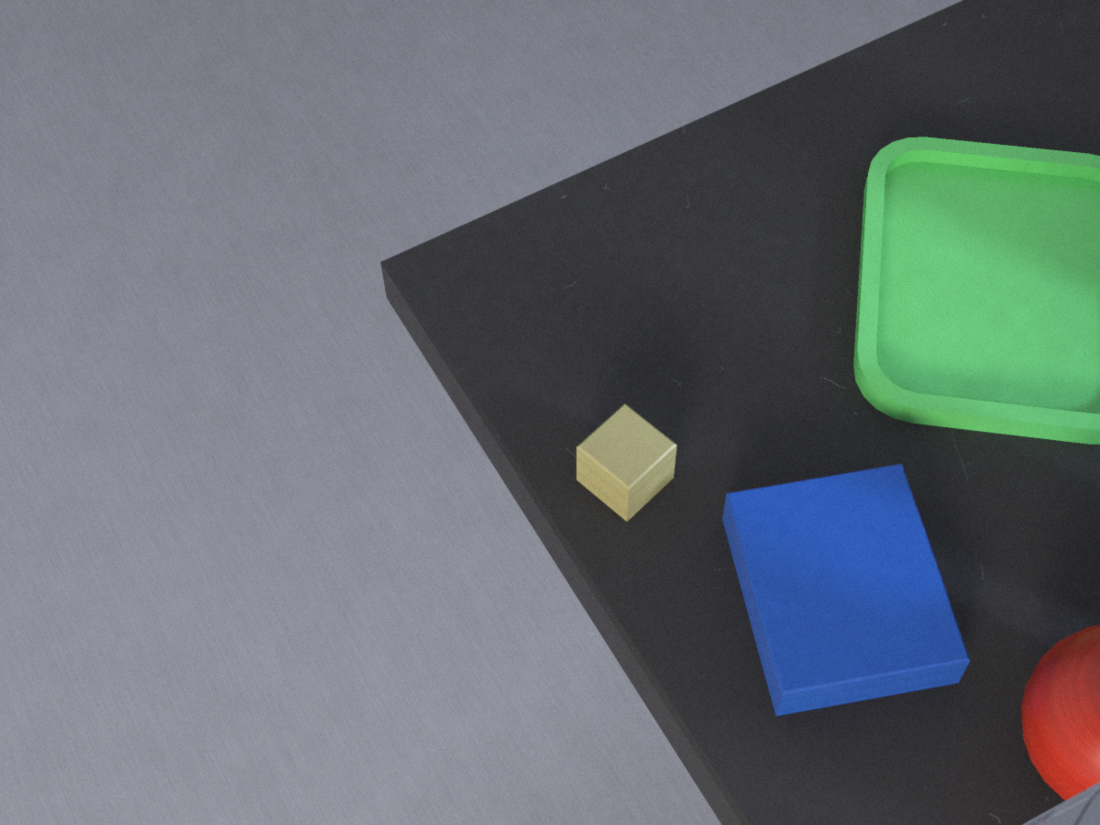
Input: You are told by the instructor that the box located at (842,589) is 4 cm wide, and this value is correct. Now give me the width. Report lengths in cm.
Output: 4
